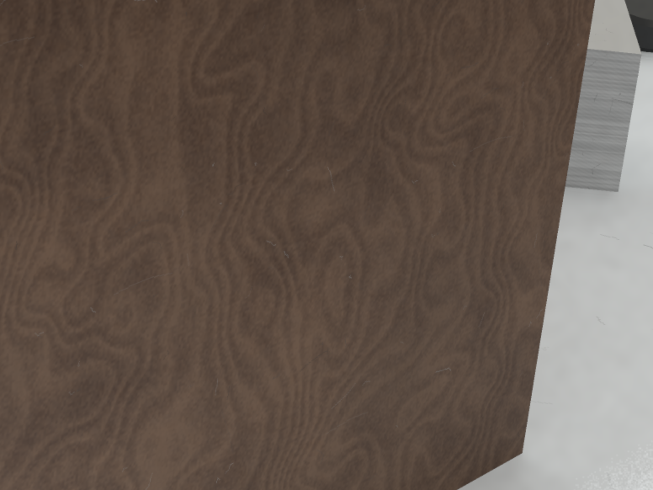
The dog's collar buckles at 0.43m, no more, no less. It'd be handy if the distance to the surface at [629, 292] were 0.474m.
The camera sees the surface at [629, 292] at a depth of 0.709m.
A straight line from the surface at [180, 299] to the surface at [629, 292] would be 0.251m long.
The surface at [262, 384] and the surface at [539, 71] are 0.1m apart.
